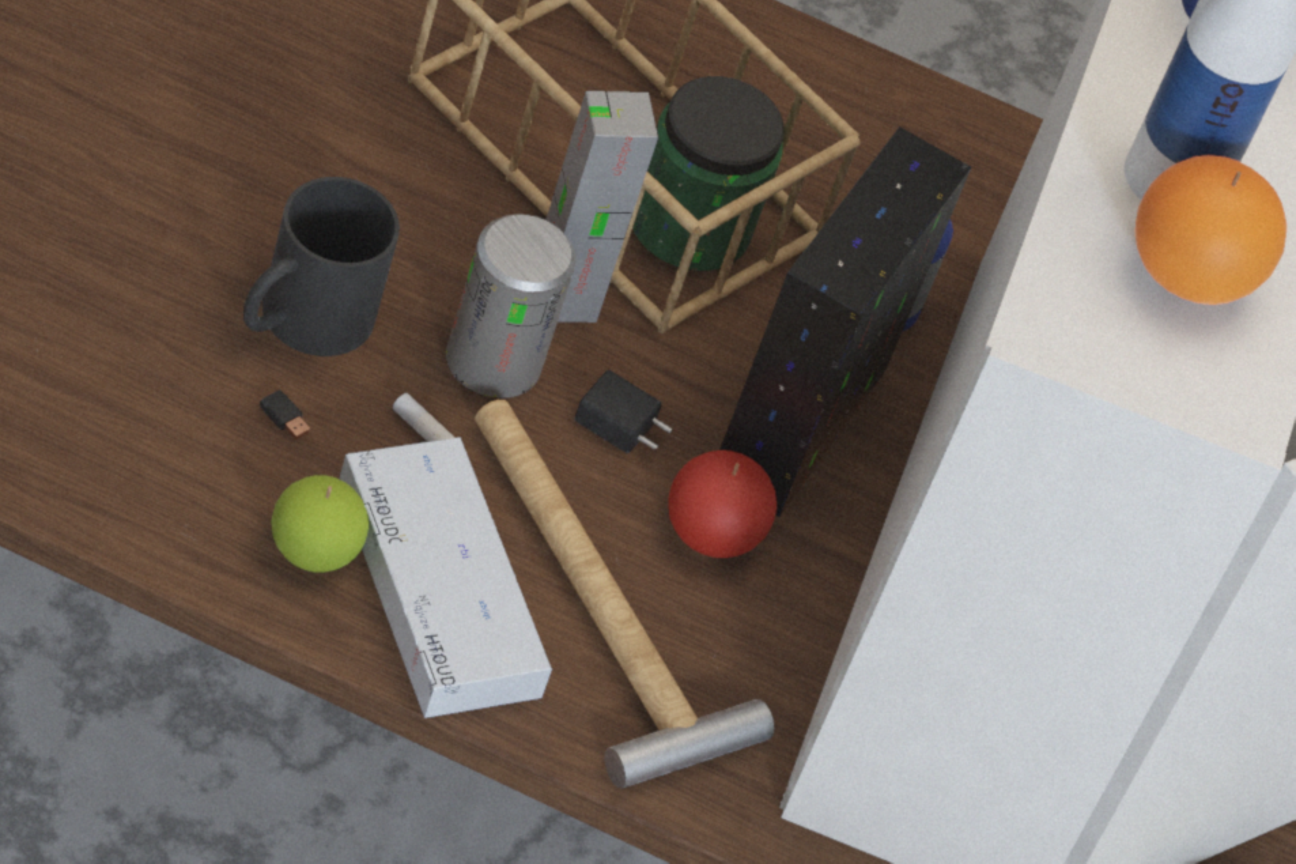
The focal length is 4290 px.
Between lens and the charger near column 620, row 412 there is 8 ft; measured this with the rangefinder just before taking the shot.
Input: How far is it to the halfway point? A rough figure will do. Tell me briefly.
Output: Going by the figure you gave, it's 4 ft.
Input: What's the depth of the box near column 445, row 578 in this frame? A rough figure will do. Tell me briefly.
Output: That's 8 ft.
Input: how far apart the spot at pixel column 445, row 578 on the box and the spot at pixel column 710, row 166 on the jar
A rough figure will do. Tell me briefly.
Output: 1 ft
